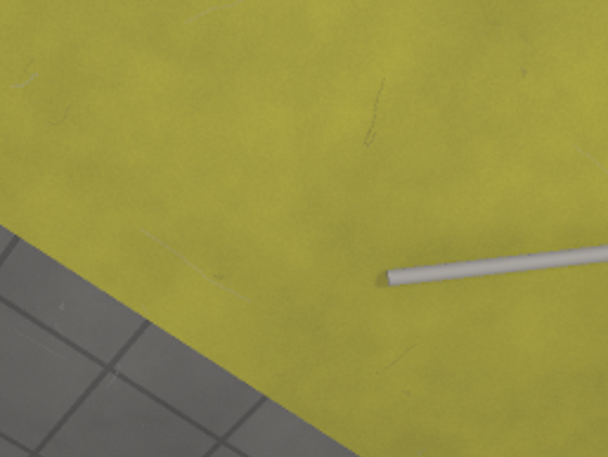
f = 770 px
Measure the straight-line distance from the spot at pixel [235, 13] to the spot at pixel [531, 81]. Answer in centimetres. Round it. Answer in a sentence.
The distance from the spot at pixel [235, 13] to the spot at pixel [531, 81] is 8 centimeters.
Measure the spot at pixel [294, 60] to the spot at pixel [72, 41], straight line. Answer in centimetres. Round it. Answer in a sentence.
From the spot at pixel [294, 60] to the spot at pixel [72, 41] it is 6 centimeters.
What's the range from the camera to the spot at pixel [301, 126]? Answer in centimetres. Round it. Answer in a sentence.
The distance between the lens and the spot at pixel [301, 126] is 22 centimeters.
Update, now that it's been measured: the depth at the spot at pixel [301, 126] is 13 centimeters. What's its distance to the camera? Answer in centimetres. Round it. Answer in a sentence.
Along the camera's viewing axis, the spot at pixel [301, 126] is 13 centimeters out.
